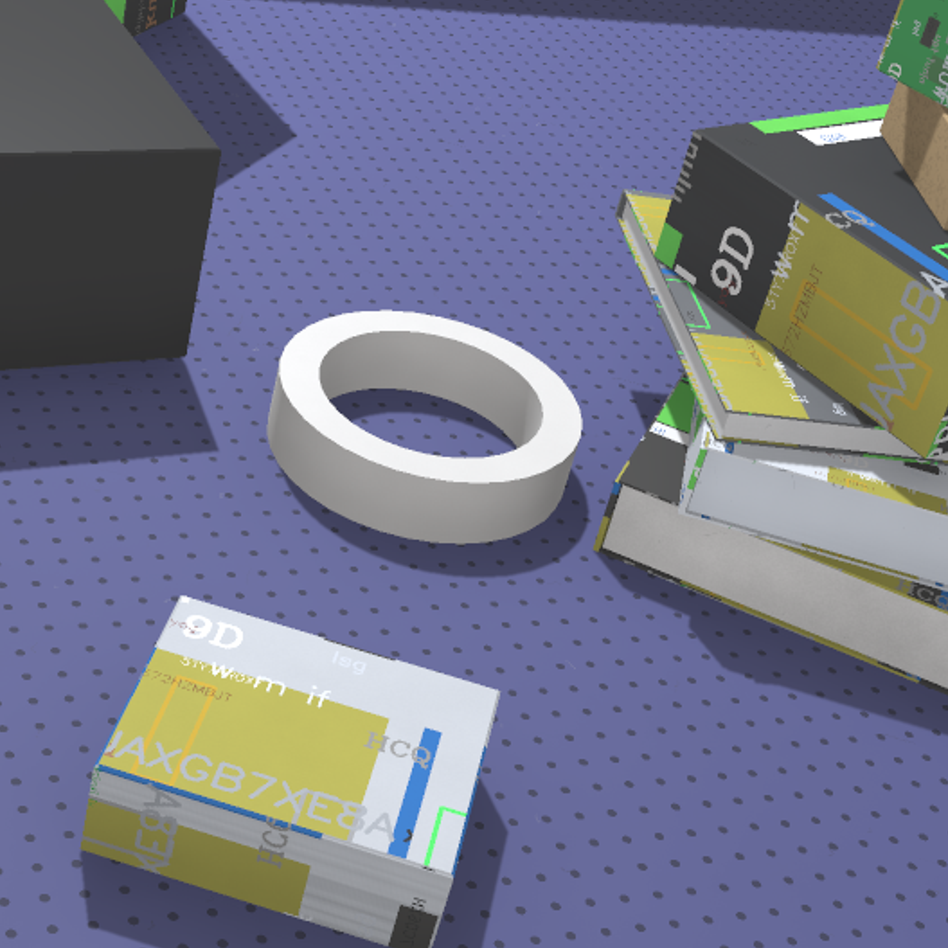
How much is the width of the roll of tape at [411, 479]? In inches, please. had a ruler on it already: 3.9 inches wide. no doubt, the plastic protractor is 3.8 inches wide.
No need to estimate: it's 3.9 inches.
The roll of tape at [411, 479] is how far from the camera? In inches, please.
Depth: 24.4 inches.
